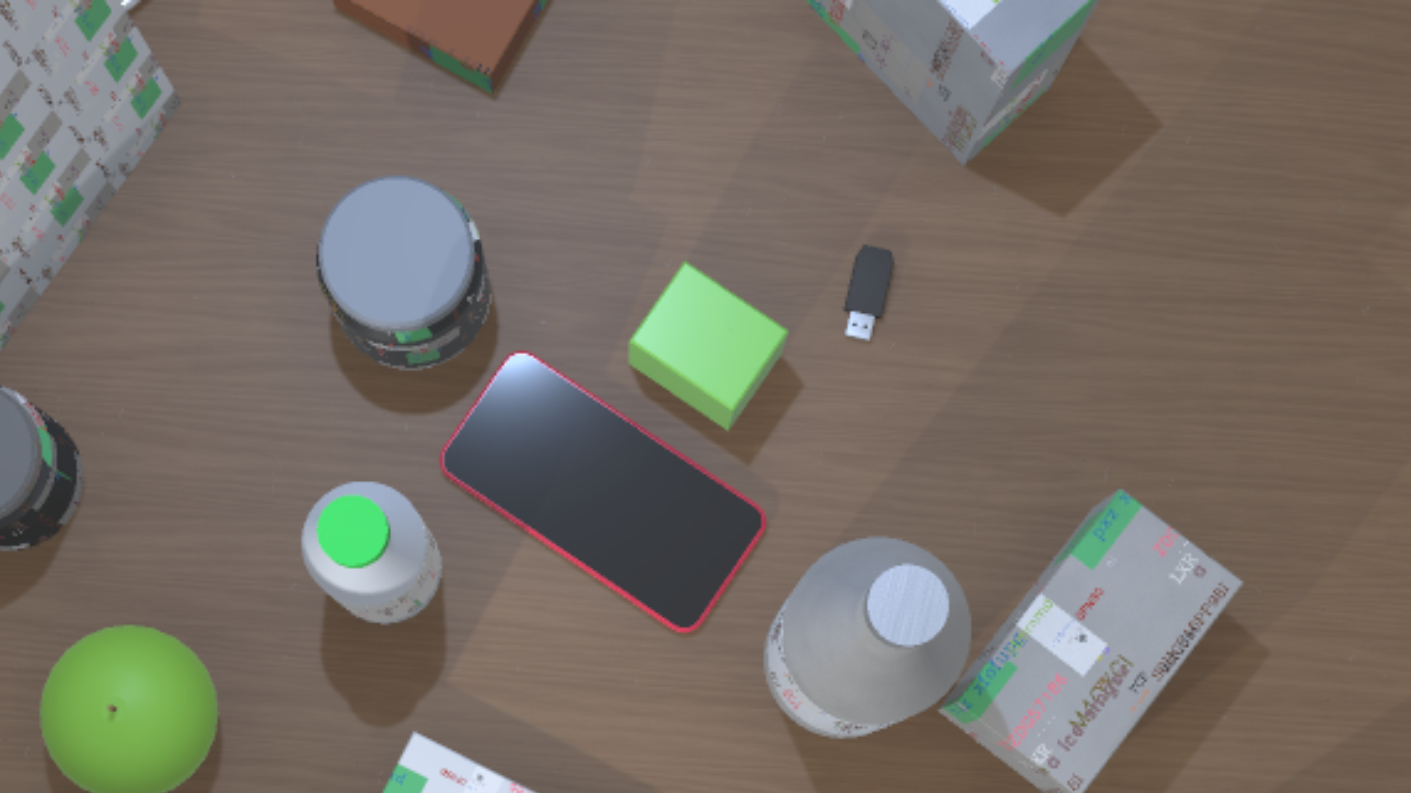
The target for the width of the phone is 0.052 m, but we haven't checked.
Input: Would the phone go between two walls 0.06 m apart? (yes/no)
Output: no
